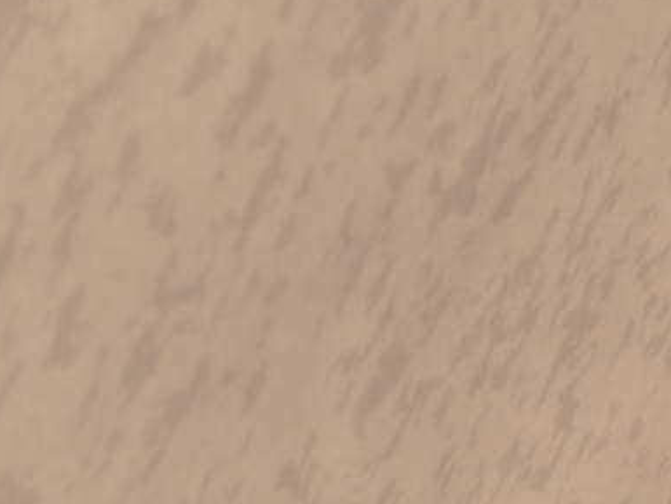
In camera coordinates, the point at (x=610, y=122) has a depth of 41 cm.
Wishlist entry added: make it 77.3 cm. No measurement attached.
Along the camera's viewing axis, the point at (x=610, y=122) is 41 cm out.
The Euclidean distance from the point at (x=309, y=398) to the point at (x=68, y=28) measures 7 cm.
